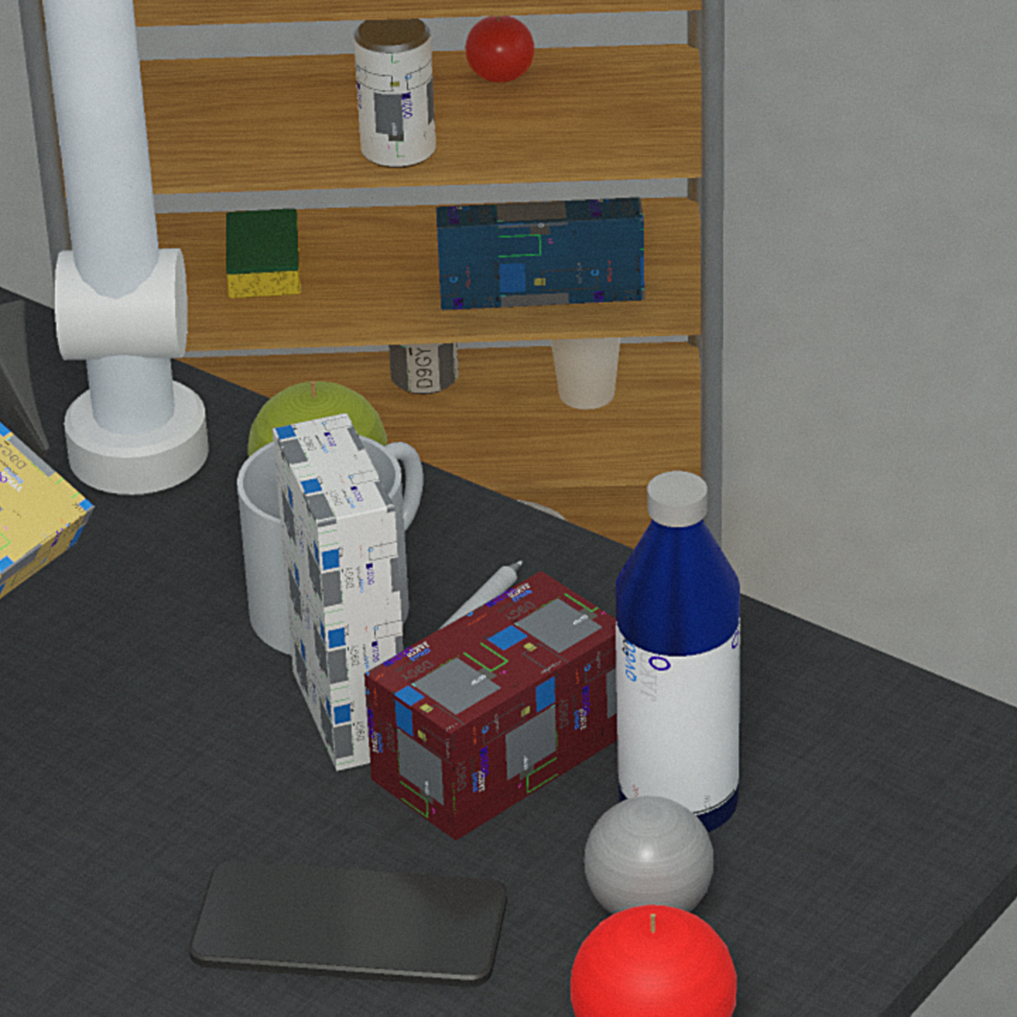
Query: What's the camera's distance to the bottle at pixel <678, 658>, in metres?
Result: 1.86 m
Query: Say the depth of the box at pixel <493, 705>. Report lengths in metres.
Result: 1.9 m
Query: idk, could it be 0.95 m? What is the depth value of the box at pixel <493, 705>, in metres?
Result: 1.9 m
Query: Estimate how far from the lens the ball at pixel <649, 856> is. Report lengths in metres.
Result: 1.83 m
